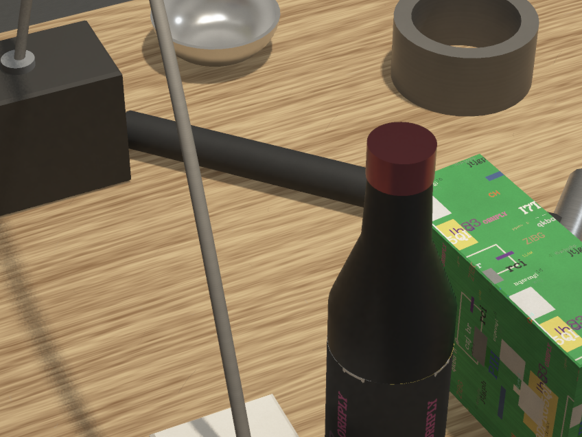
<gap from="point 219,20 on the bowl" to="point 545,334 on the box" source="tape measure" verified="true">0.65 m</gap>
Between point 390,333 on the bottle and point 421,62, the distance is 0.54 m.
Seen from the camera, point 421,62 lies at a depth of 1.45 m.
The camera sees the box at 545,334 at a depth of 1.04 m.
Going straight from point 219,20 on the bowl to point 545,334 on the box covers 0.65 m.
